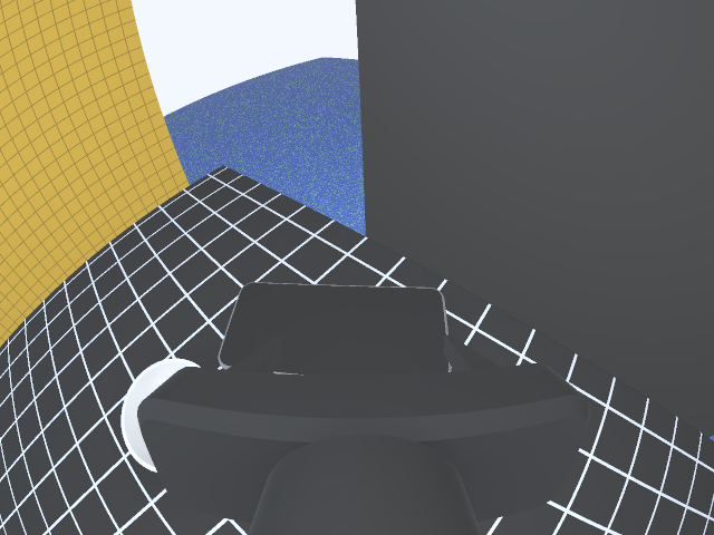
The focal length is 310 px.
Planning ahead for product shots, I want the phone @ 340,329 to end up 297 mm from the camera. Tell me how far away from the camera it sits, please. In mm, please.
197 mm

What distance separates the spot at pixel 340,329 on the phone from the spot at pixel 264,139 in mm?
2549 mm

